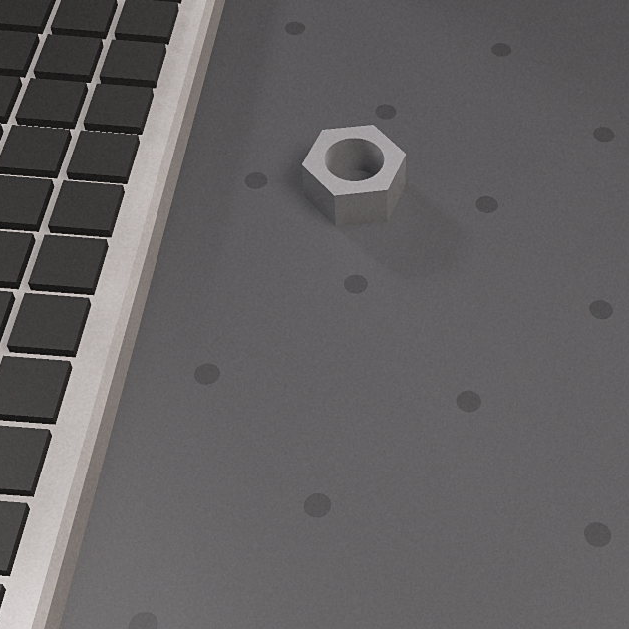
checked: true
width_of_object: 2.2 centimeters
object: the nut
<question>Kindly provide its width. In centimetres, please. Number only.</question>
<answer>2.2</answer>
